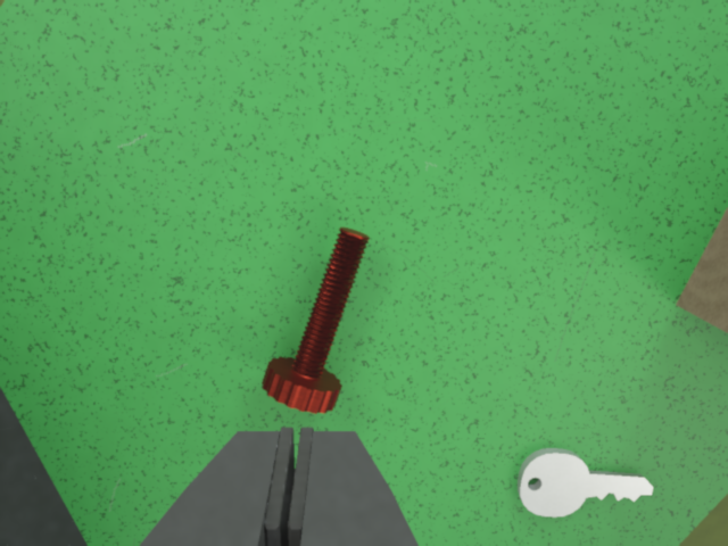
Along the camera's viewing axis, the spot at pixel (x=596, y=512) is 0.201 metres out.
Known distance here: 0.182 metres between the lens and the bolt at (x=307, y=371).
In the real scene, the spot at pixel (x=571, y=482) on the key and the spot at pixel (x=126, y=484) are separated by 0.126 metres, point to point.
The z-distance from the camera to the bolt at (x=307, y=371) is 0.182 metres.
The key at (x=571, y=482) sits 0.204 metres from the camera.
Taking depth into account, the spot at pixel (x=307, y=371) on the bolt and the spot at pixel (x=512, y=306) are 0.058 metres apart.
